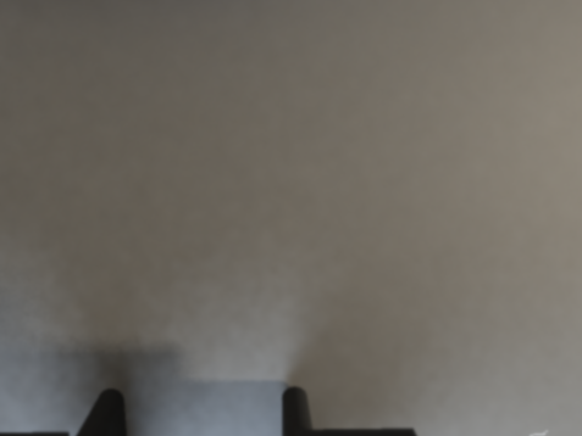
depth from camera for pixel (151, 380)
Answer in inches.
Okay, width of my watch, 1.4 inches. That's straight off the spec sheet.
3.5 inches or so.
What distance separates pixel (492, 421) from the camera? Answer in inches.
I'd say 3.7 inches.
